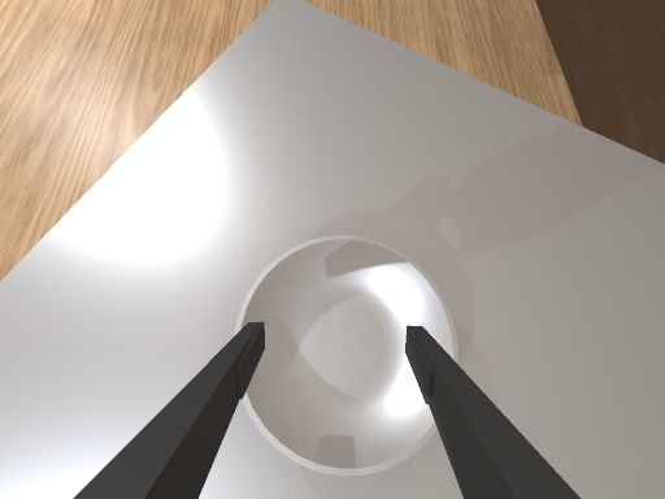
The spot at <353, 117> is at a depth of 10.4 inches.
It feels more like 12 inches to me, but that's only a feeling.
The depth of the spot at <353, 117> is 10.4 inches.
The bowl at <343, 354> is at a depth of 7.4 inches.
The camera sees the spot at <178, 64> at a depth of 10.2 inches.
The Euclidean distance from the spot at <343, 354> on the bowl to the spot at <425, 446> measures 2.8 inches.
